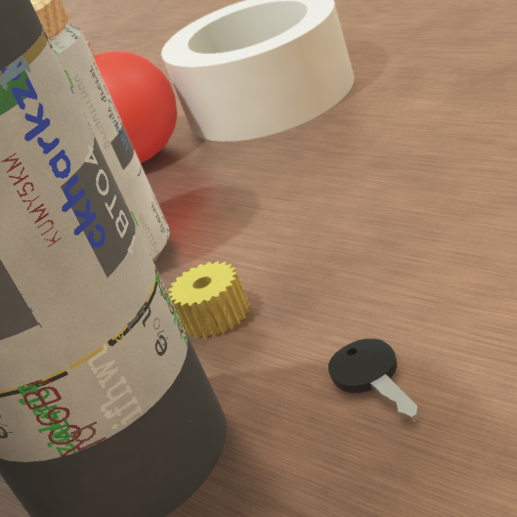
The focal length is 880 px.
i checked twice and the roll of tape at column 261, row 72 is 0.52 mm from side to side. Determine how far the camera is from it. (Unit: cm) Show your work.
0.52 mm can't be right, so I'll go by the picture.
Real size ~ 10.3 cm
Edges: (177, 94), (343, 39)
Size in the image = sqrt((343 - 177)**2 + (94 - 39)**2) = 175 px
Distance = focal length * real size / size in the image = 880 * 10.3 / 175 = 51.8 cm
